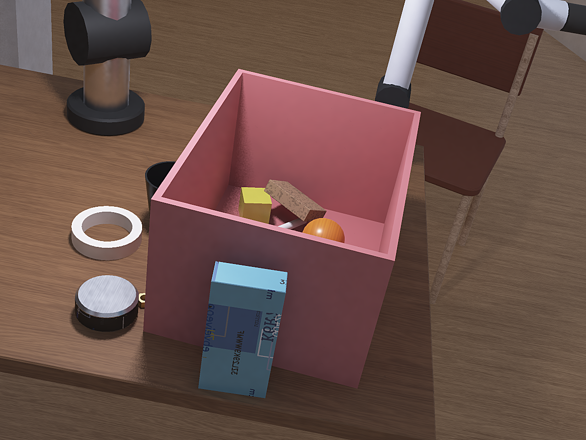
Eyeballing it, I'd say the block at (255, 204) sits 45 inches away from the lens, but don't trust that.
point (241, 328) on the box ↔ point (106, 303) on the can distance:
8.7 inches
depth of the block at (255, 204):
50.6 inches
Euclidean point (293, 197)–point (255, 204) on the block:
2.5 inches
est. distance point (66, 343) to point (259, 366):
10.3 inches
